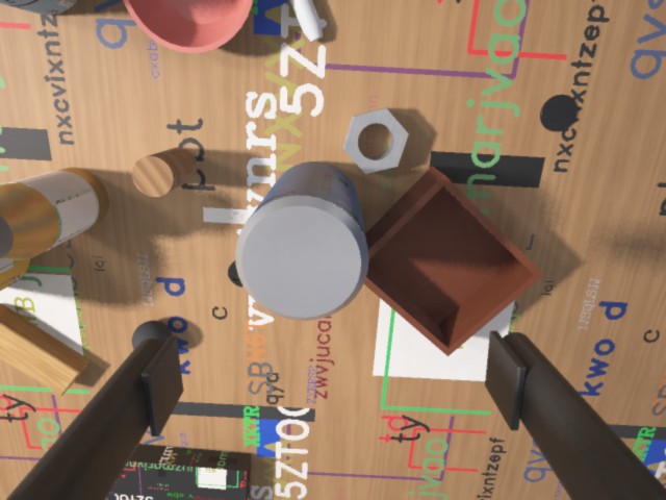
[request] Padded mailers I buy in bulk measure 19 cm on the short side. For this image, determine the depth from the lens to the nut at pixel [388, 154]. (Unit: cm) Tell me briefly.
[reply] Somewhere near 29.2 cm.
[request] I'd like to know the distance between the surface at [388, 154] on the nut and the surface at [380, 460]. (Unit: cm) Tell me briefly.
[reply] Around 28.6 cm.
